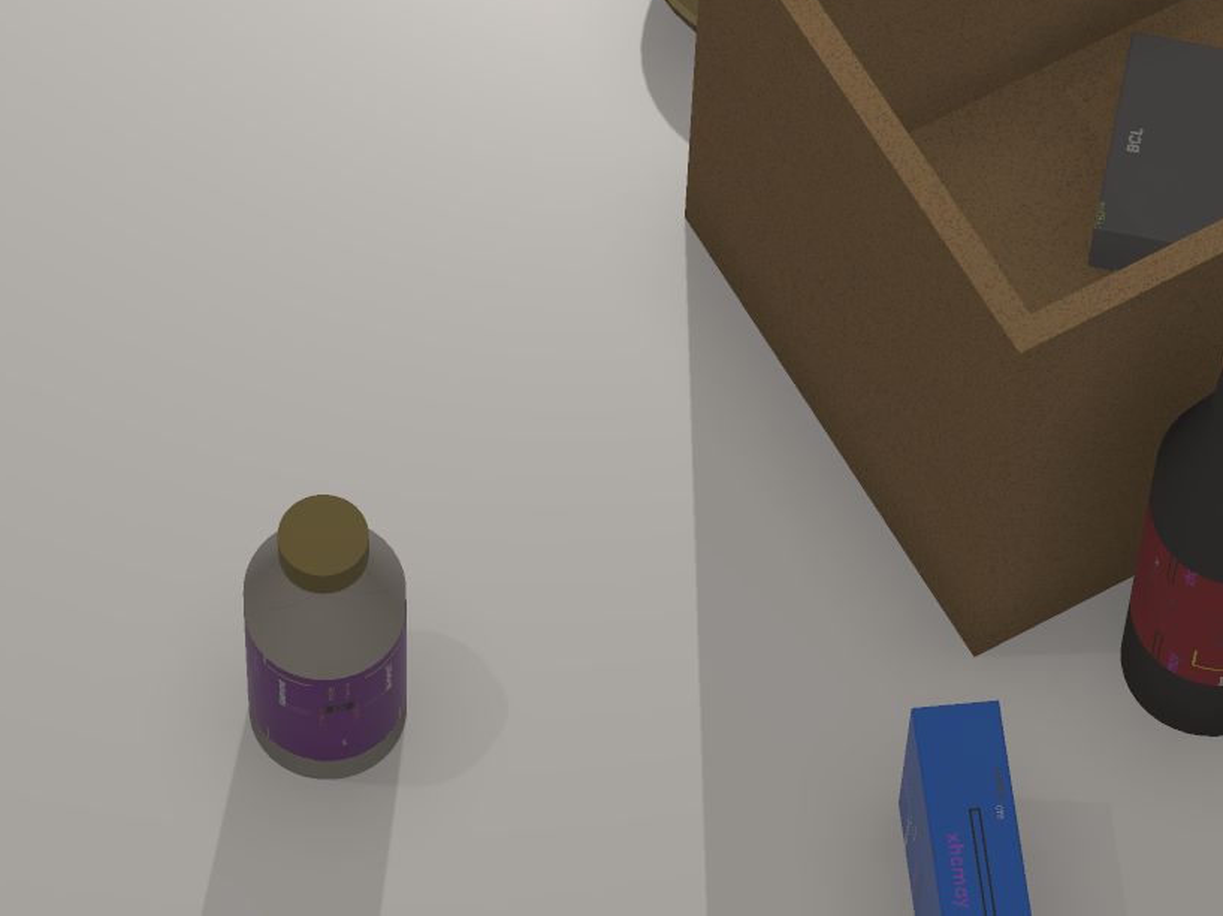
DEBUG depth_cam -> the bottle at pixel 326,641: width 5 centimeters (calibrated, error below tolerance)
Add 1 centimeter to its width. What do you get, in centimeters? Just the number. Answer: 6
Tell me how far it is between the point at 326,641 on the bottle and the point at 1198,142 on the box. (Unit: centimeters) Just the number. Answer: 37
